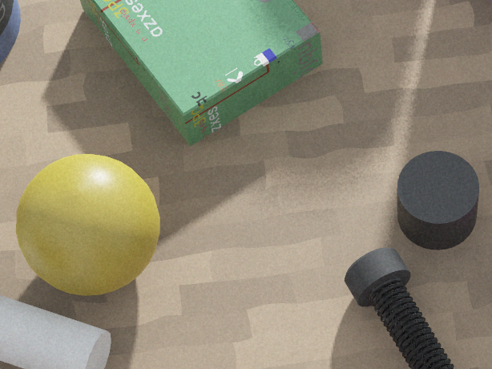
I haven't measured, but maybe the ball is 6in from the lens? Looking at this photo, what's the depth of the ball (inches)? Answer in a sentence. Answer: The depth of the ball is 24.1in.
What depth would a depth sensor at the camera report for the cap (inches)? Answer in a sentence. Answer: The distance from the camera to the cap is 25.5in.
